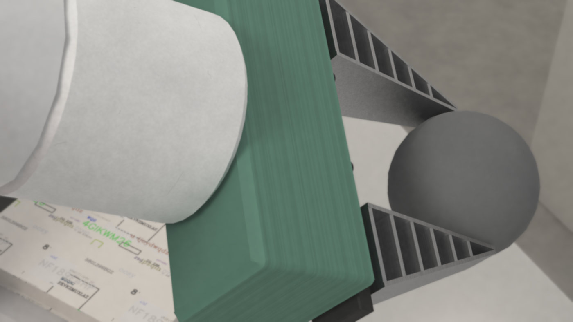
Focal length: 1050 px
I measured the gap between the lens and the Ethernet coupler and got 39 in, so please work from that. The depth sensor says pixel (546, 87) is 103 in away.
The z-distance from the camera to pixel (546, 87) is 103 in.
